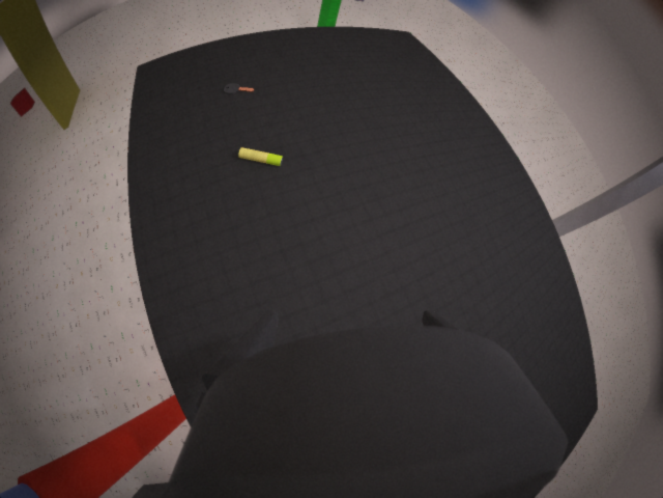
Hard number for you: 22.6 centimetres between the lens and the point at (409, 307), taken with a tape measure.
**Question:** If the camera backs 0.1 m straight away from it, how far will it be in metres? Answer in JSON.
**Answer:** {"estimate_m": 0.326}

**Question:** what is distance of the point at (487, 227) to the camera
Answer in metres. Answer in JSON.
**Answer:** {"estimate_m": 0.274}

